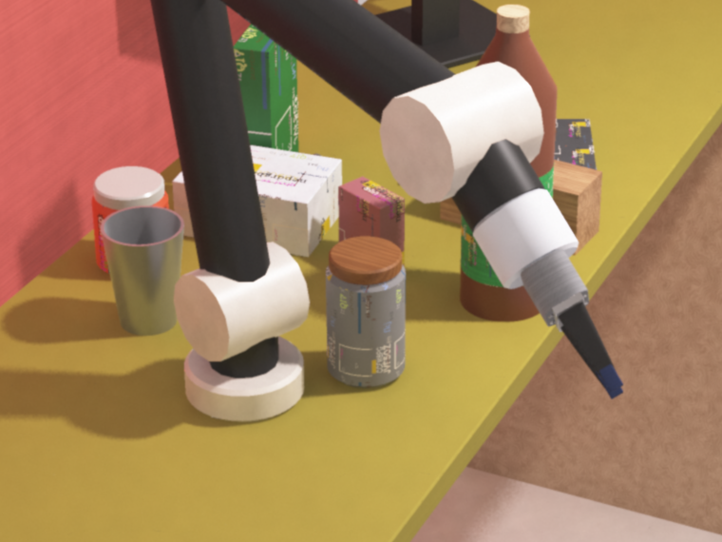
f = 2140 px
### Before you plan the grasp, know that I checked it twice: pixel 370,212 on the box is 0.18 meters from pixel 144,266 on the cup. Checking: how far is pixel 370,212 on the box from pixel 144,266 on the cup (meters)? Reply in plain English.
A string stretched from pixel 370,212 on the box to pixel 144,266 on the cup would measure 0.18 meters.

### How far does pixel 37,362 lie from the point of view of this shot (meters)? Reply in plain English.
Along the camera's viewing axis, pixel 37,362 is 1.47 meters out.

